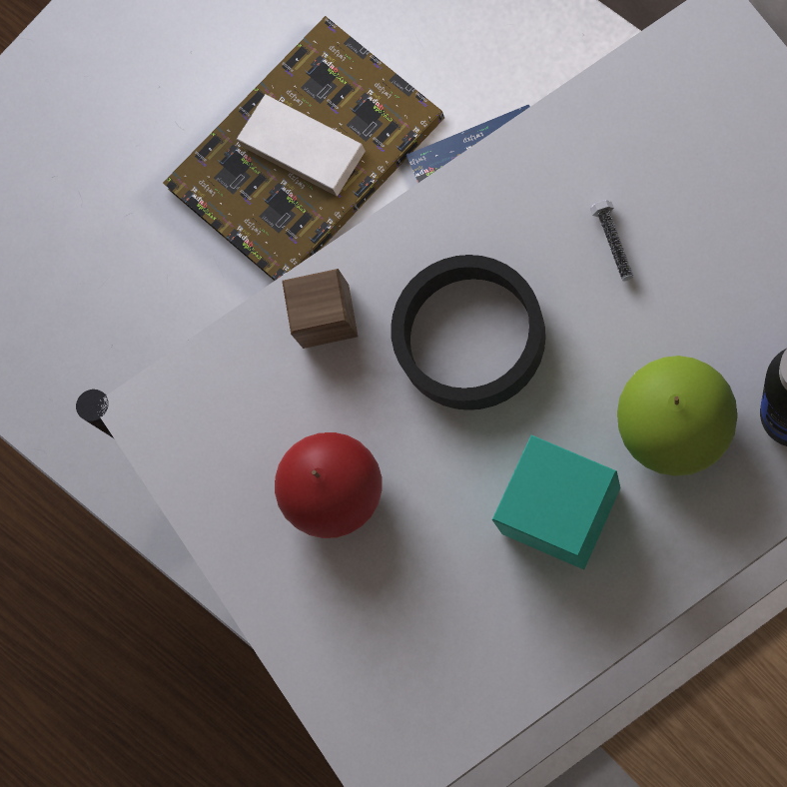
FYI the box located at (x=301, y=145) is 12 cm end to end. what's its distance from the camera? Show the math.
True size = 12.0 cm (your figure)
Opposite edges: (249, 118), (351, 171)
Size in pixels = sqrt((351 - 249)**2 + (171 - 118)**2) = 115 px
Focal length ~ 1650 px
Depth = focal length * true size / size in pixels = 1650 * 12.0 / 115 = 172.2 cm
